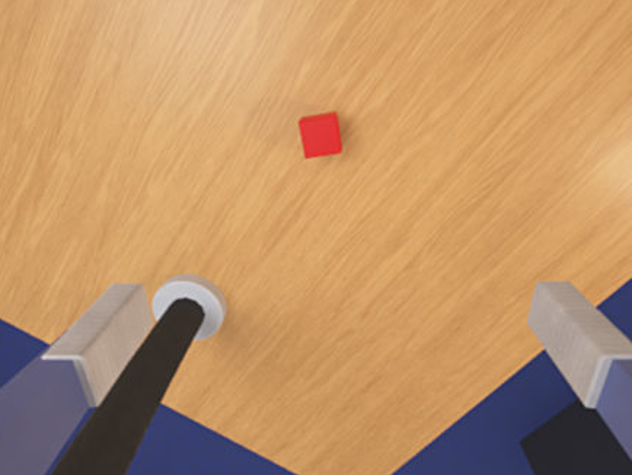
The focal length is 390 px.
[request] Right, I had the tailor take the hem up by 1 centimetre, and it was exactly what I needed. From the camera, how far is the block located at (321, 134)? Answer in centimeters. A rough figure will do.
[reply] 37
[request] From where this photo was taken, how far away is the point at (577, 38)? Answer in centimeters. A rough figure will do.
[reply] 35
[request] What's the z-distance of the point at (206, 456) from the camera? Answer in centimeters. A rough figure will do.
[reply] 189
